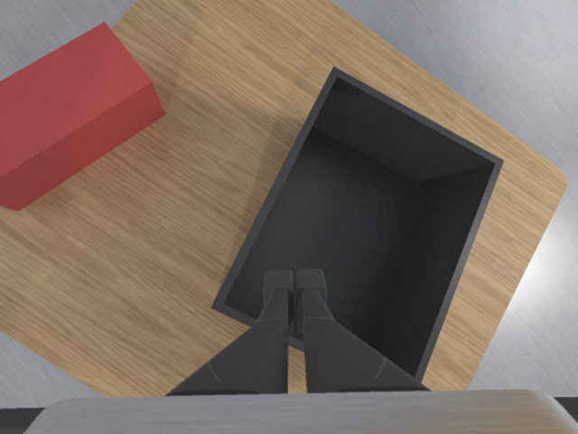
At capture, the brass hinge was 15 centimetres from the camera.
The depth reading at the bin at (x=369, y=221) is 31 centimetres.
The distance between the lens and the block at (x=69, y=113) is 23 centimetres.
